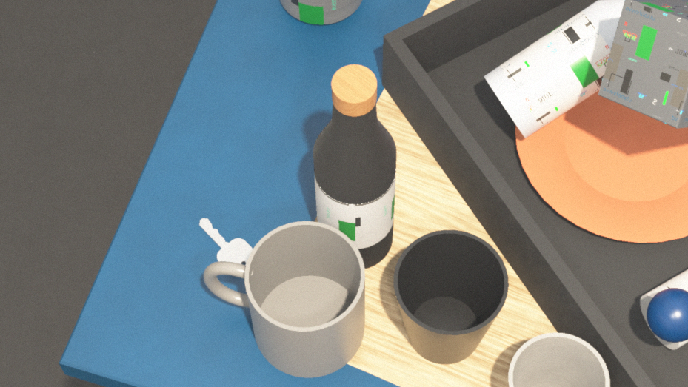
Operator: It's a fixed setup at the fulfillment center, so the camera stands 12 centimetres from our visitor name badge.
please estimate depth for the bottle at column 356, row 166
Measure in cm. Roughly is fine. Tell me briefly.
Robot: The range from the camera to the bottle at column 356, row 166 is 95 centimetres.
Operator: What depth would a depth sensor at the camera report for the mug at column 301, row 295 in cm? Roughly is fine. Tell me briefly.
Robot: The mug at column 301, row 295 has a depth from the camera of 108 centimetres.
